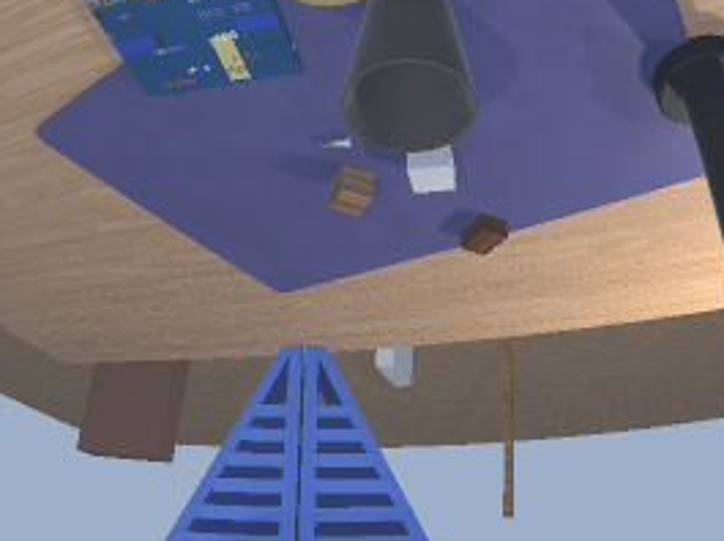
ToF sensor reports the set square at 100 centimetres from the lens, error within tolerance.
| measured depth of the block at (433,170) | 56.7 centimetres |
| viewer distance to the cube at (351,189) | 60.1 centimetres |
